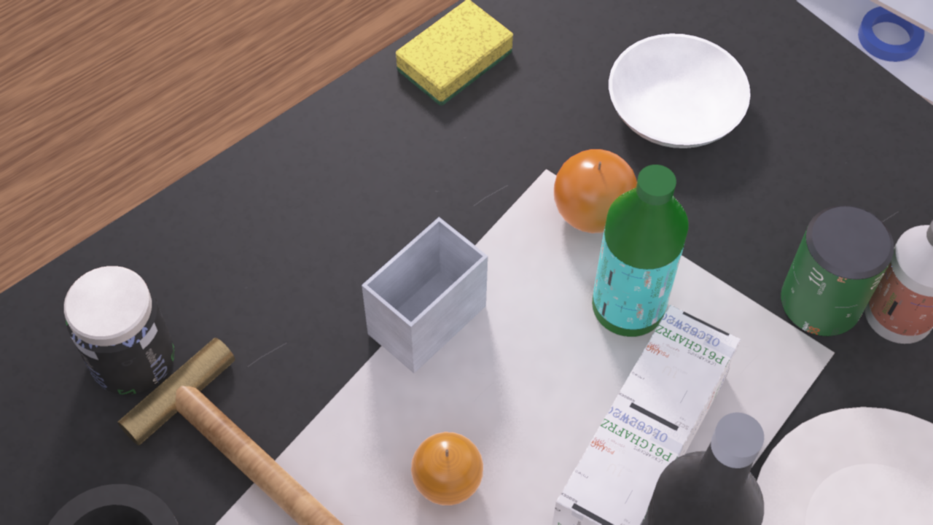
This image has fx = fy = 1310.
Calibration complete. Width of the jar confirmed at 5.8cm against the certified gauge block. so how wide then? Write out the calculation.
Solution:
Actual size ≈ 5.8 cm (given)
No estimate is needed, so the answer is 5.8 cm.
